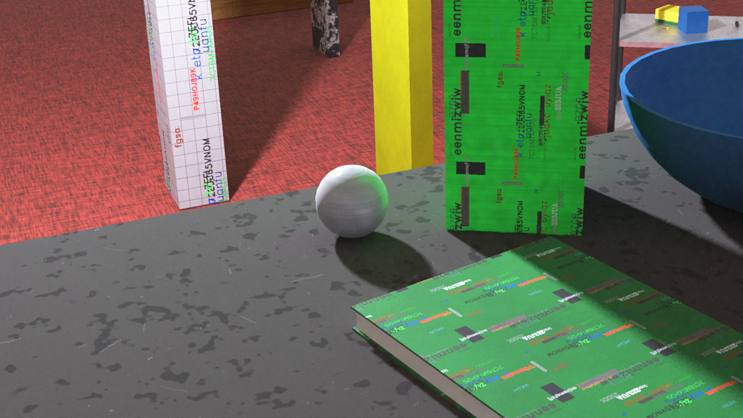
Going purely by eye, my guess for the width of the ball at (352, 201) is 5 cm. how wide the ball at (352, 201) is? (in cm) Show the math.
Depth ≈ 61.5 cm
Endpoints: (316, 201), (388, 201)
Apparent size = 388 - 316 = 72 px
Focal length ≈ 1150 px
Physical size = depth * apparent size / focal length = 61.5 * 72 / 1150 = 3.9 cm
